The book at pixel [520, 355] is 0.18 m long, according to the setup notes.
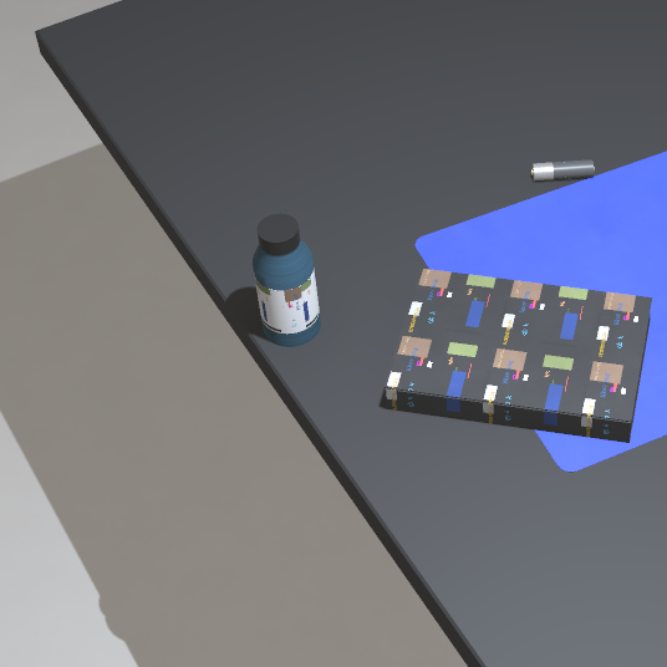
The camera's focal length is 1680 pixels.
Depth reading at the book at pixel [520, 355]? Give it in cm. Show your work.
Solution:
Actual size = 18.0 cm (as stated)
Edges: (400, 336), (641, 370)
Apparent size = √((641 − 400)² + (370 − 336)²) = 243 px
Distance from the camera = focal length × actual size ÷ apparent size = 1680 × 18.0 ÷ 243 = 124.4 cm
